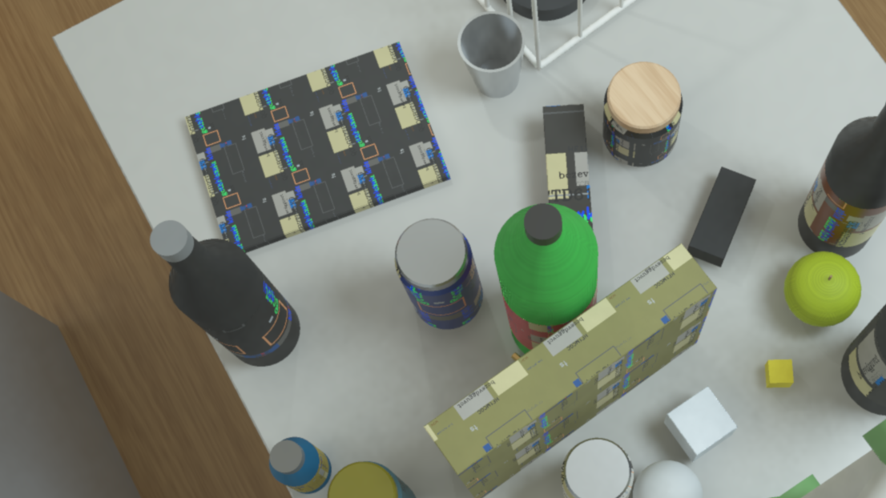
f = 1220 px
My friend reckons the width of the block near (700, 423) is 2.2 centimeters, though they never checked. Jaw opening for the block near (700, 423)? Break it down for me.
Depth ≈ 116.9 cm
Edge pixels: (676, 440), (723, 407)
Size in the image = √((723 - 676)² + (440 - 407)²) = 57 px
Actual size = depth × size in the image / focal length = 116.9 × 57 / 1220 = 5.5 cm
